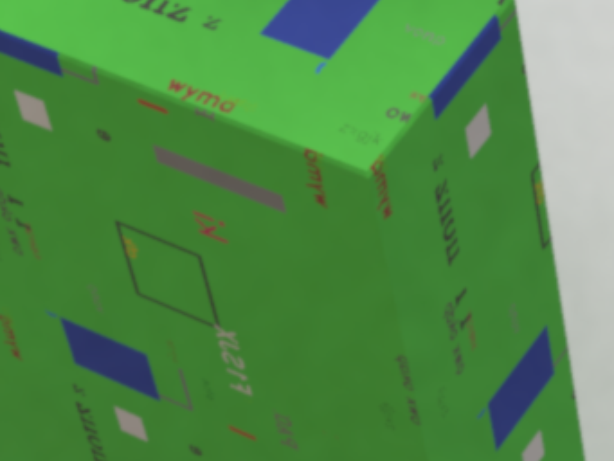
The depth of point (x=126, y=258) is 72.7 cm.
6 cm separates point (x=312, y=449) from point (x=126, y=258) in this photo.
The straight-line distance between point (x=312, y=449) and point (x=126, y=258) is 6 cm.
